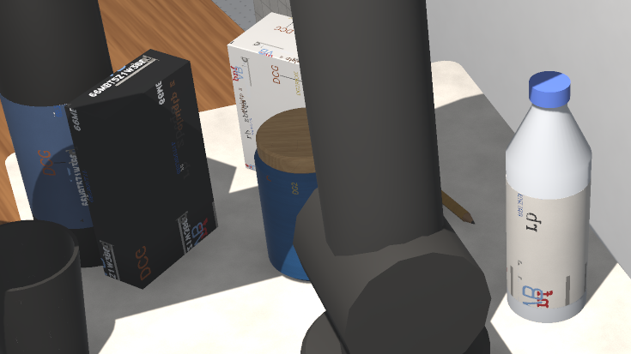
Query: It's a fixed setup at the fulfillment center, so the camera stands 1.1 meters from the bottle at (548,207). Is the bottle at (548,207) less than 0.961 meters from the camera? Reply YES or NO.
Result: NO
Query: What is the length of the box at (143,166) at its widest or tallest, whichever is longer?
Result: 0.175 meters
